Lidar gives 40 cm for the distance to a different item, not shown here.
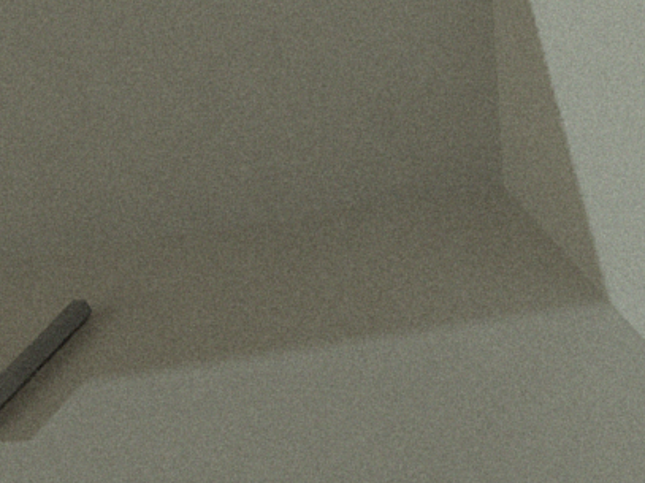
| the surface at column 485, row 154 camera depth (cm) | 52 |
